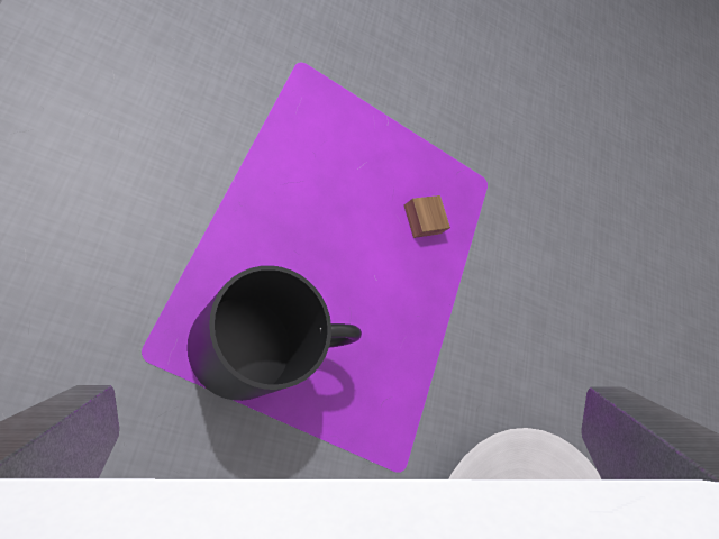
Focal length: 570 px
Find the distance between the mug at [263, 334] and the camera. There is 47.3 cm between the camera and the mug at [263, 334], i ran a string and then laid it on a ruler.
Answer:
47.3 cm, as you mentioned.
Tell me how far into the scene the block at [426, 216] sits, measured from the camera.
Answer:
56.2 cm.
